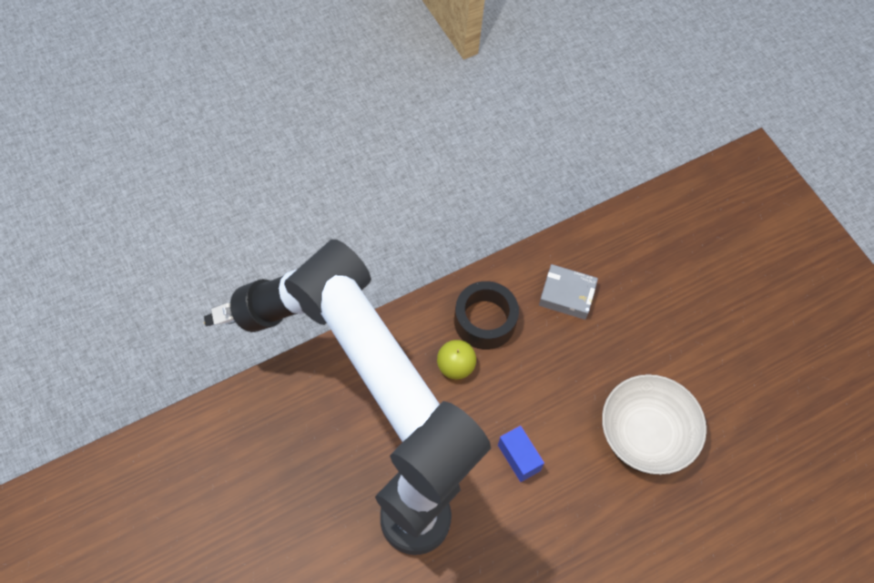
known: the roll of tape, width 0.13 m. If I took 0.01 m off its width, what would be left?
It works out to 0.12 m.
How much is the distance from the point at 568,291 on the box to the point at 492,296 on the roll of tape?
It comes to 0.16 m.
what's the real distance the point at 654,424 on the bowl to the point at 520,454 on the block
Straight line: 0.29 m.
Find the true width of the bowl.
0.2 m
